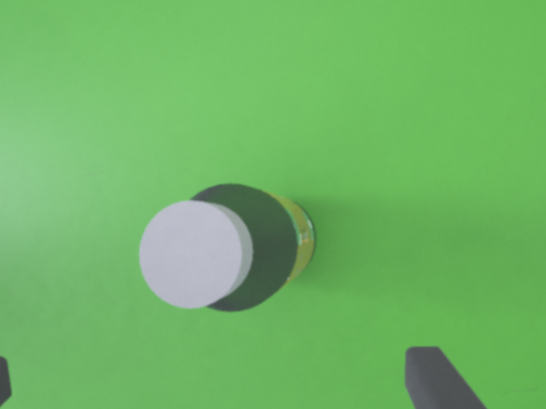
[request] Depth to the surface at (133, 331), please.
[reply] around 26.6 centimetres
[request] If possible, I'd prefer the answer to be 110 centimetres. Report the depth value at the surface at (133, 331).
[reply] around 26.6 centimetres
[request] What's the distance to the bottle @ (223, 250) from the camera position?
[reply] around 12.7 centimetres
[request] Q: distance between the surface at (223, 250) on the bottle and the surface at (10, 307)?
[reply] around 21.7 centimetres
